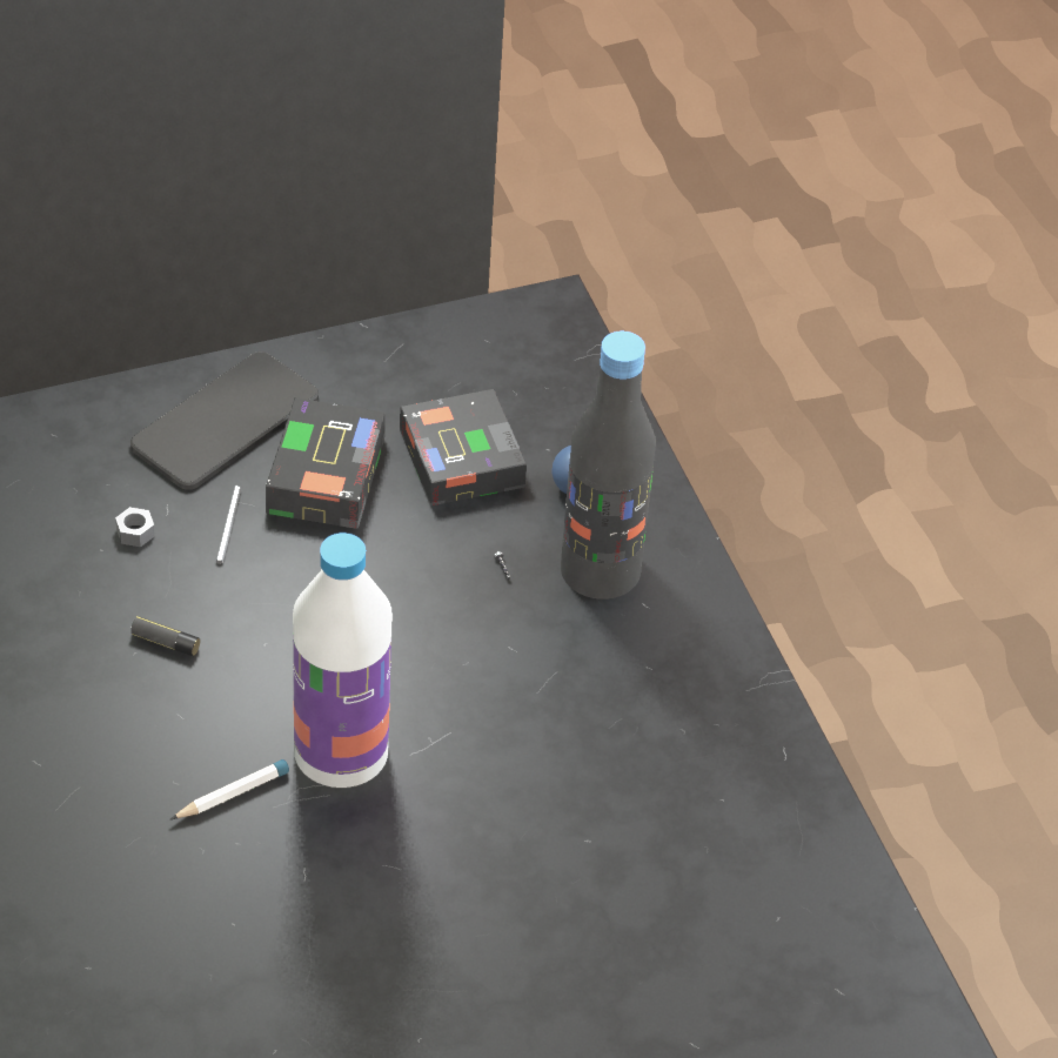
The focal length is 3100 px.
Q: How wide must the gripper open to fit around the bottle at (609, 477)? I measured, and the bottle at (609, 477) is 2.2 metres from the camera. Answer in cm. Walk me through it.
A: Distance from the camera ≈ 220.0 cm (your figure)
Opposite edges: (569, 461), (652, 469)
Span in the image = √((652 - 569)² + (469 - 461)²) = 83 px
Physical span = distance from the camera · span in the image / focal length = 220.0 · 83 / 3100 = 5.9 cm
